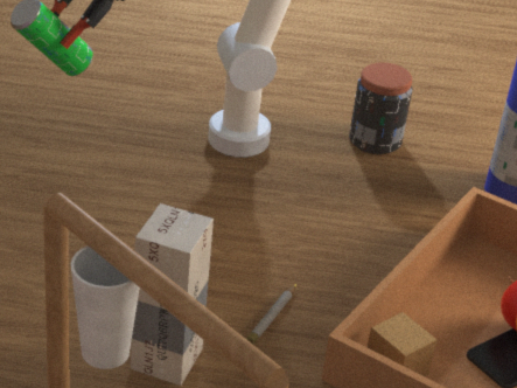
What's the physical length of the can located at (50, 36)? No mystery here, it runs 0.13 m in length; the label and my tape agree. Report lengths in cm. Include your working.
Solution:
Real size = 13.0 cm (given)
Answer: 13.0 cm
